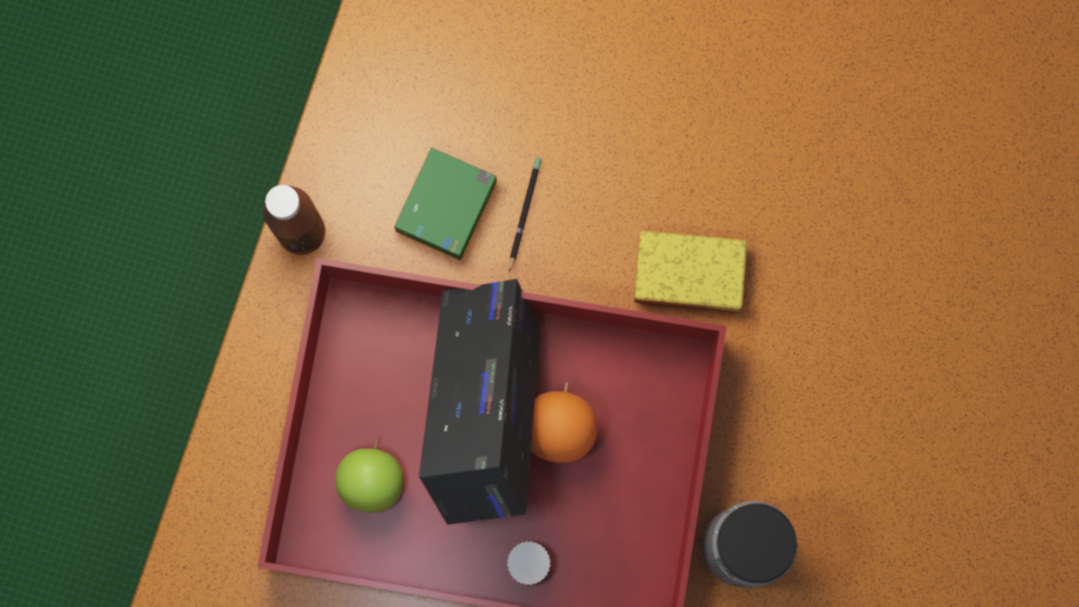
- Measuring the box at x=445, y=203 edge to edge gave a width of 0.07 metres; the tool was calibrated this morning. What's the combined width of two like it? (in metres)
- 0.14 metres.
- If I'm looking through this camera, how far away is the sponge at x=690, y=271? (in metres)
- 1.72 metres.
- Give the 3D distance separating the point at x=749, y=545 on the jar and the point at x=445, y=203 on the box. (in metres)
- 0.43 metres.
